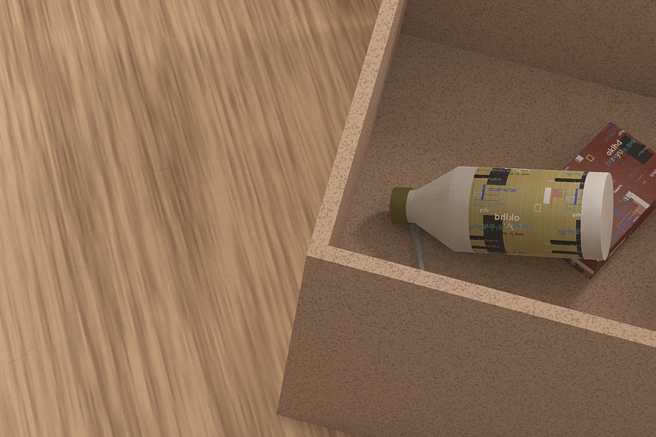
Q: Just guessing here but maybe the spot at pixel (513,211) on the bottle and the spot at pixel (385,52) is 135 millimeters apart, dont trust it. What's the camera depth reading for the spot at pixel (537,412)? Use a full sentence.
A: The depth of the spot at pixel (537,412) is 1038 millimeters.
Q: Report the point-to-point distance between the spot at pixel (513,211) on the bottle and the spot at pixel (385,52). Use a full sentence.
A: The segment joining the spot at pixel (513,211) on the bottle and the spot at pixel (385,52) has a length of 170 millimeters.
